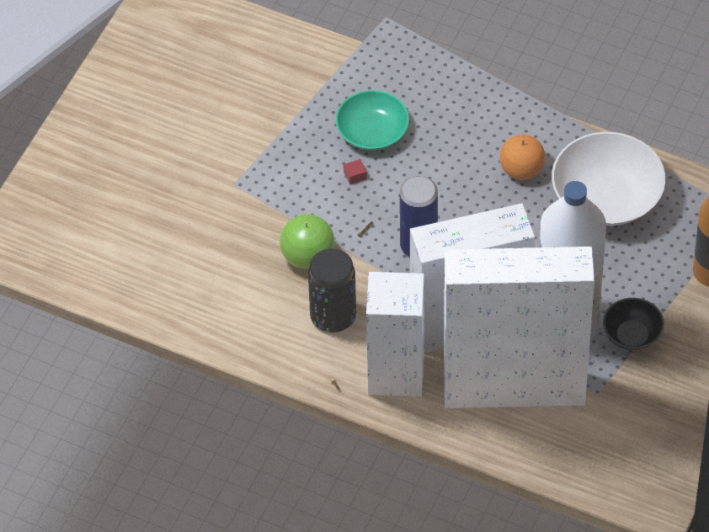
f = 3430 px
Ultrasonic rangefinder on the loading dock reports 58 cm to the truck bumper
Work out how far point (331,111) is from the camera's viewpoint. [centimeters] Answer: approx. 499 cm
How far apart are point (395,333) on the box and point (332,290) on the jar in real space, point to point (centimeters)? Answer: approx. 14 cm
